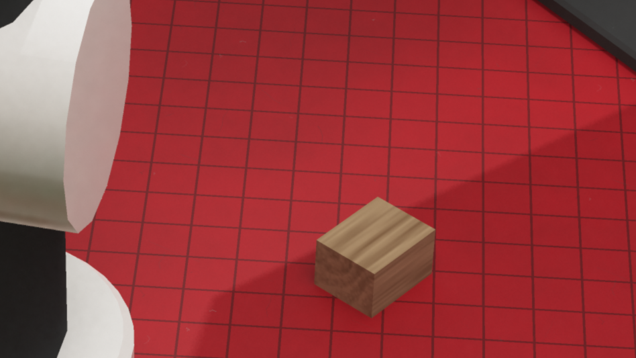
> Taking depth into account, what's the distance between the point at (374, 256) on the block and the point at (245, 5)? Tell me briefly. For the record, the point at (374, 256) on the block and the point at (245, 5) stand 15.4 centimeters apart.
Based on your figure, 15.4 centimeters.
